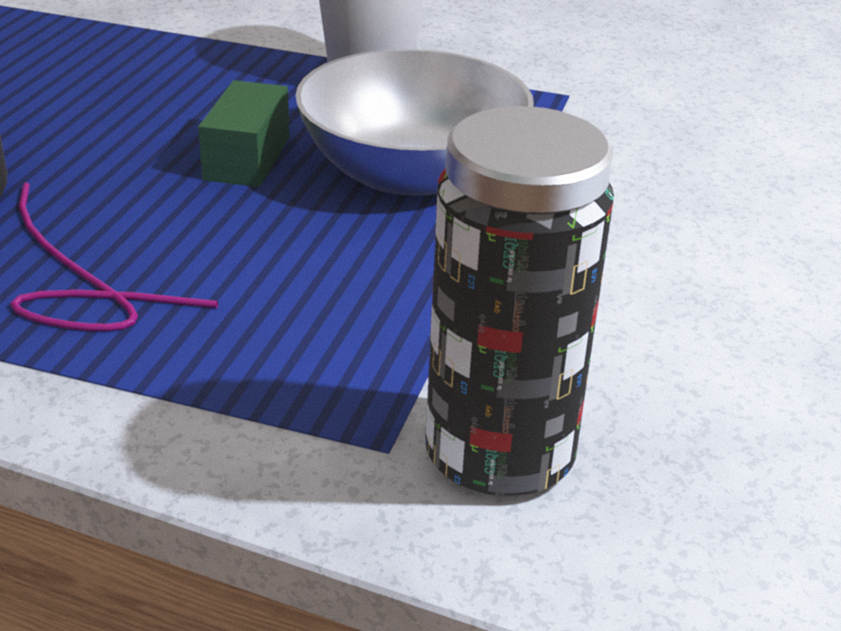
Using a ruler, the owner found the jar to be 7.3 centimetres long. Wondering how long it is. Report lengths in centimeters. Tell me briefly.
7.3 centimetres, going by the figure you gave.
